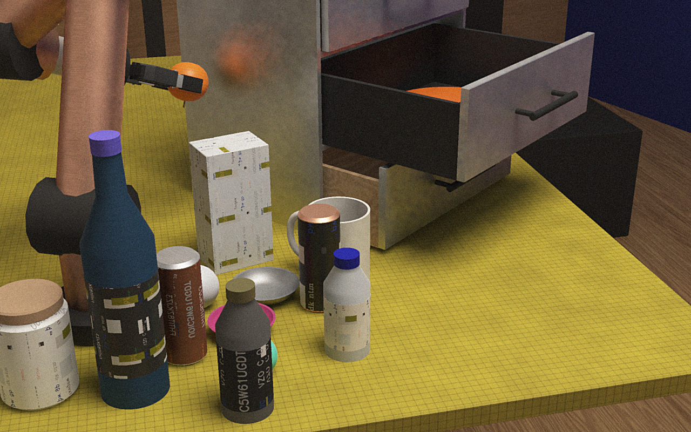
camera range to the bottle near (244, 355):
36.5 inches
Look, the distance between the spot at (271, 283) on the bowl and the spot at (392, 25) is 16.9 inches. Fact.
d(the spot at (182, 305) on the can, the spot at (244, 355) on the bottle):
5.2 inches
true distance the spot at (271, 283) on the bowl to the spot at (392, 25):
16.9 inches
